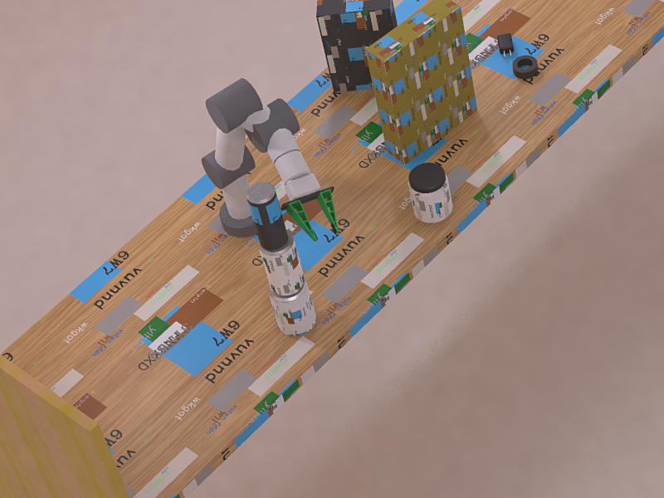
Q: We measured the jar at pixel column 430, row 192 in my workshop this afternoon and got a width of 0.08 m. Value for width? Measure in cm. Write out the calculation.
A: Real size = 8.0 cm (given)
So the width is 8.0 cm.
